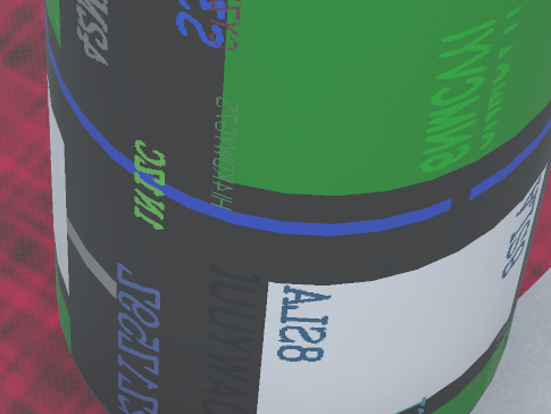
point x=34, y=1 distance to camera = 39.4 centimetres
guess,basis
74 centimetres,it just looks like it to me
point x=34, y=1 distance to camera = 39.4 centimetres
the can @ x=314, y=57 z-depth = 26.1 centimetres
